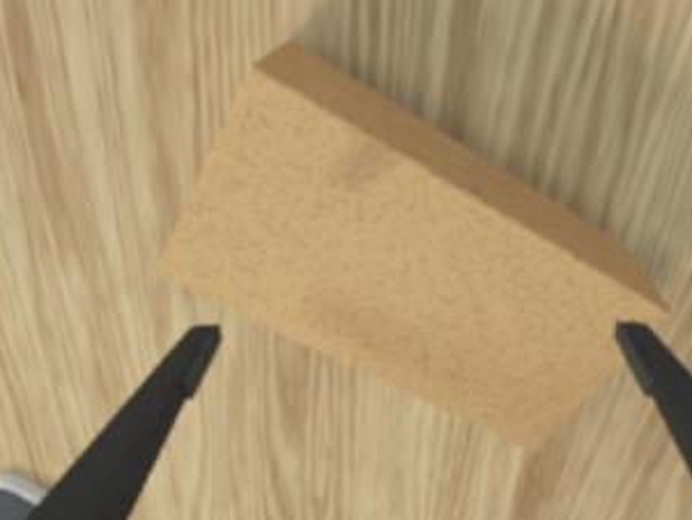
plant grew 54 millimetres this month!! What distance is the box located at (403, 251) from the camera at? 165 millimetres
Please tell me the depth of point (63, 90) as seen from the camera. 205 millimetres
